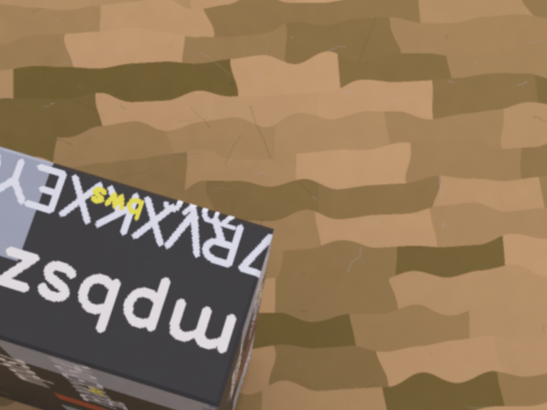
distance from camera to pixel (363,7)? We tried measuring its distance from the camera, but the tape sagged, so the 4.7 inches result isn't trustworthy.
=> about 17.9 inches
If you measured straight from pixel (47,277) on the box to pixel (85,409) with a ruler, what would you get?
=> about 4.4 inches
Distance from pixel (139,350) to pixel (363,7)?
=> about 9.3 inches
